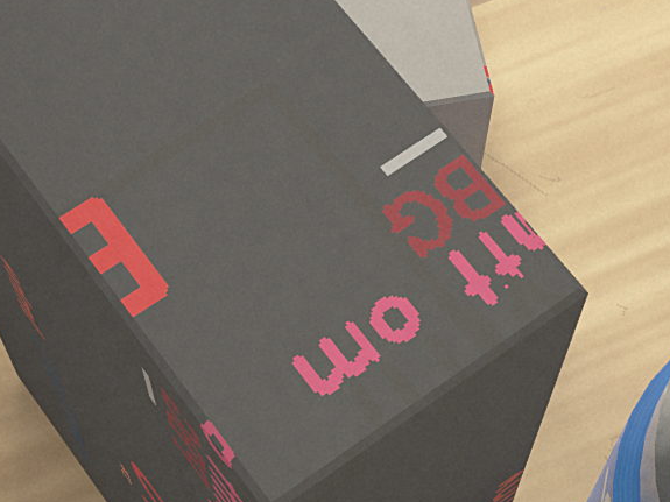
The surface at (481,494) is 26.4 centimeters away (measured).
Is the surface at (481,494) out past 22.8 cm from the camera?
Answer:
yes
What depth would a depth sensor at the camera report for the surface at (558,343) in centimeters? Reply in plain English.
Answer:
21.7 cm.
